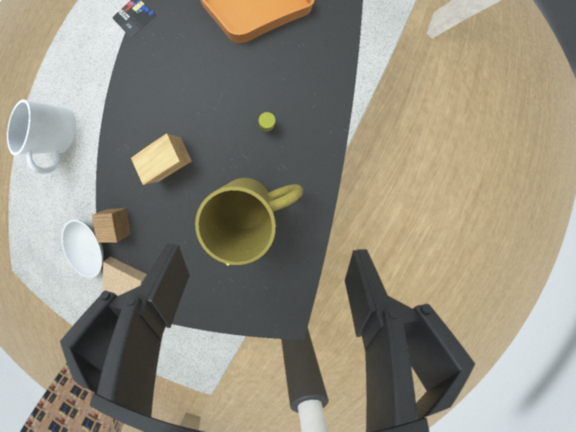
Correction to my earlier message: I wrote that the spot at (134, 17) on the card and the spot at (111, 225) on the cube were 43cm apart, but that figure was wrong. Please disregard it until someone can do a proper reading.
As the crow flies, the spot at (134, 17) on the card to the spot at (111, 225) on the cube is 33.3cm.
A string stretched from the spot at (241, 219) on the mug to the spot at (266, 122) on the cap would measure 13cm.
